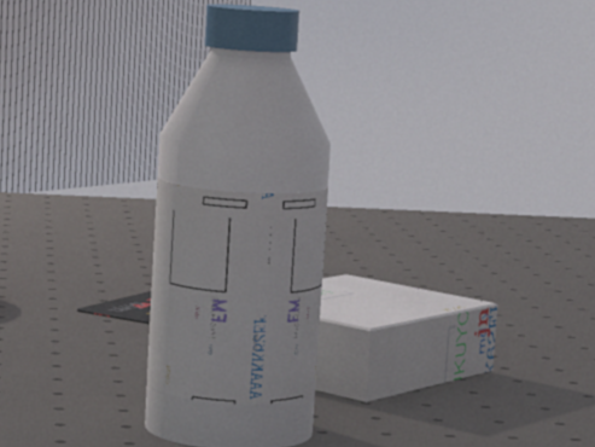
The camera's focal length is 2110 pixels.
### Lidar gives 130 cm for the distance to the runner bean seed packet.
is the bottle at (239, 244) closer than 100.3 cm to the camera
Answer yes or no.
Yes

